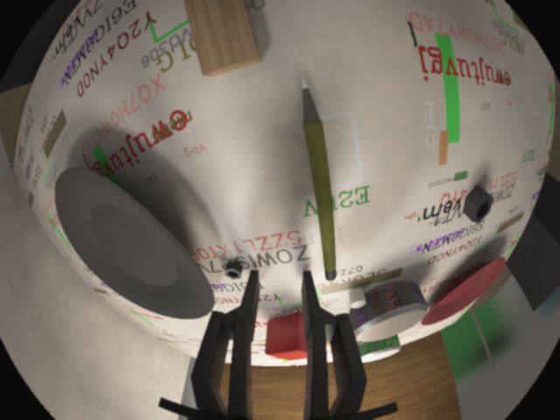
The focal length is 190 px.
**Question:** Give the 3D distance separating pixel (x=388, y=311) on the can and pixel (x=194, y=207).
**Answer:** approx. 172 mm

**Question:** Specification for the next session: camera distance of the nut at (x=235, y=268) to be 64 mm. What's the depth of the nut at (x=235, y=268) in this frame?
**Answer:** approx. 134 mm

